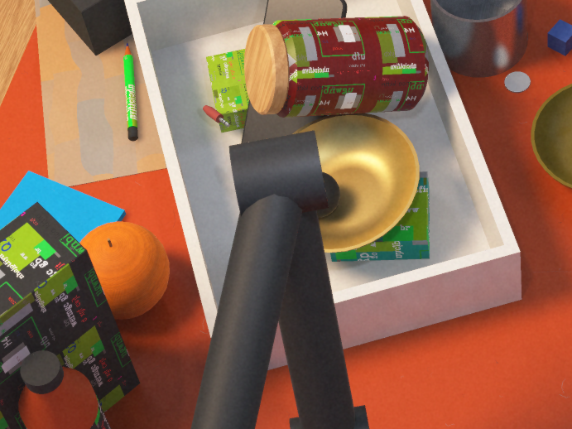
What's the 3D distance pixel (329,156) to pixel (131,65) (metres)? around 0.24 m
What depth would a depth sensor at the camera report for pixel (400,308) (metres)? around 1.47 m
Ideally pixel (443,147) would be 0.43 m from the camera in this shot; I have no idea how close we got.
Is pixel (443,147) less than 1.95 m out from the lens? yes
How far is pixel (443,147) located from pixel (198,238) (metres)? around 0.25 m
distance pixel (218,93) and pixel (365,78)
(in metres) around 0.19 m
